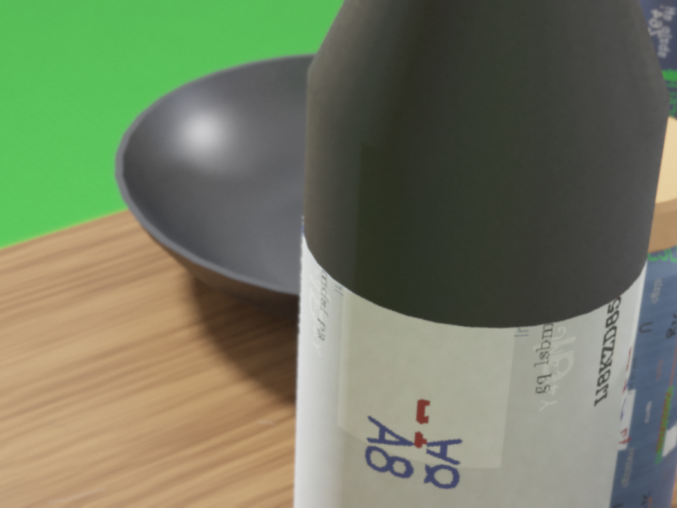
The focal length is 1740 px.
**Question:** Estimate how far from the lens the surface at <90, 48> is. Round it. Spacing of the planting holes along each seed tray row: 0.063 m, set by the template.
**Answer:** I'd say 2.64 m.

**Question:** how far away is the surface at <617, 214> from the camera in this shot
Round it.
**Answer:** I'd estimate 0.35 m.

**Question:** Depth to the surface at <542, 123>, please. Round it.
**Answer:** Roughly 0.33 m from the viewpoint.

